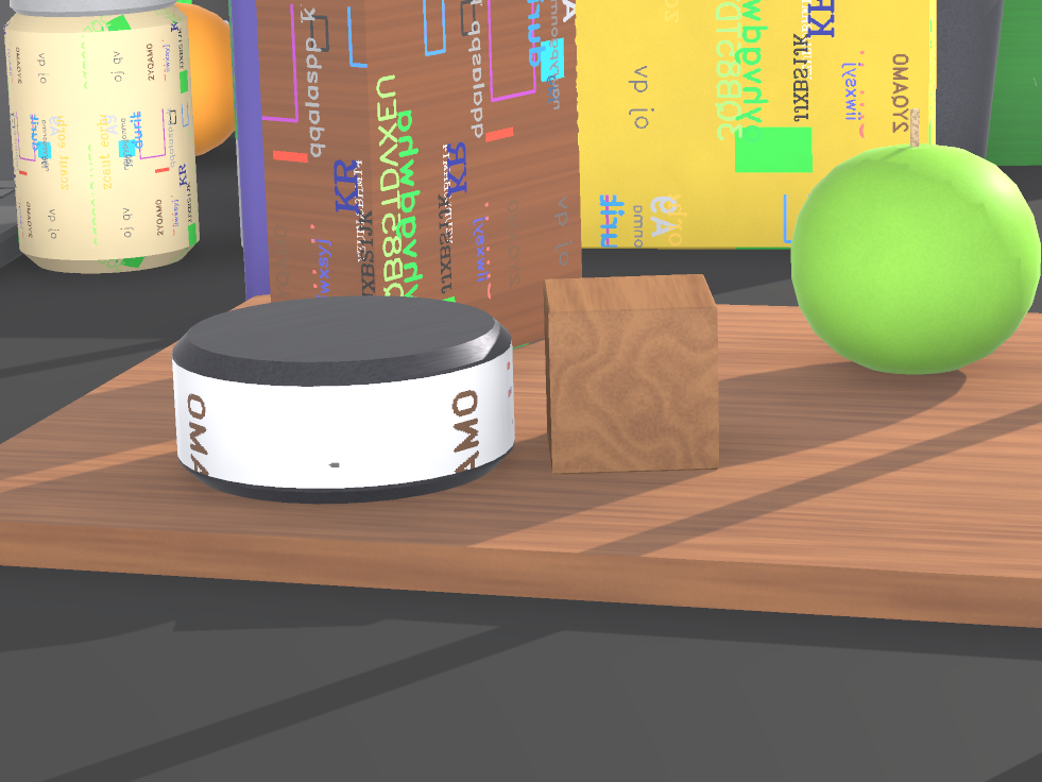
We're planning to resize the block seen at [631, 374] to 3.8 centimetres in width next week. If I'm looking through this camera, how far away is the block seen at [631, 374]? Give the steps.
Real size ~ 4.2 cm
Opposite edges: (546, 376), (717, 371)
Size in the image = sqrt((717 - 546)**2 + (376 - 371)**2) = 171 px
Focal length ~ 3000 px
Distance from the camera = focal length * real size / size in the image = 3000 * 4.2 / 171 = 73.7 cm
